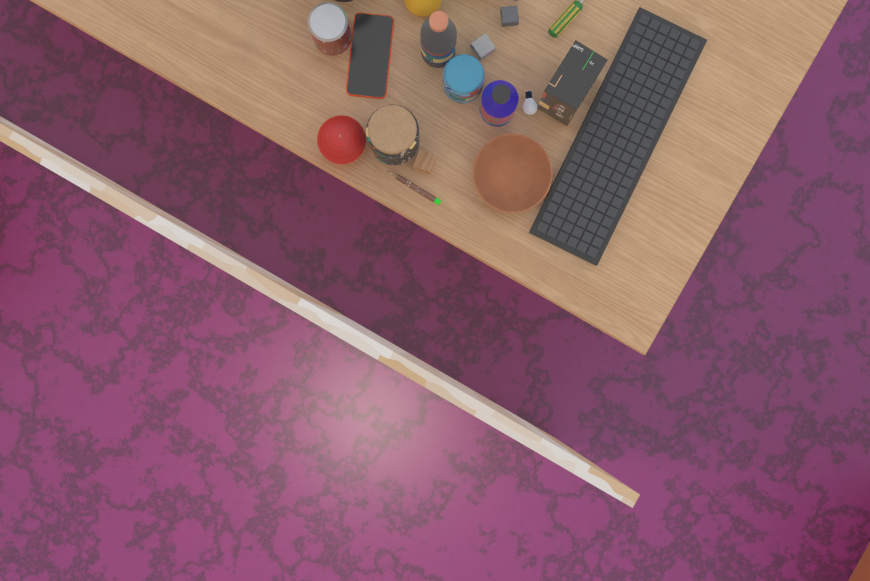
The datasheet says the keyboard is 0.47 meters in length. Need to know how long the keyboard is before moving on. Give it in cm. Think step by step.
Actual span ≈ 47.0 cm (given)
There's nothing to calculate: the length is 47.0 cm.
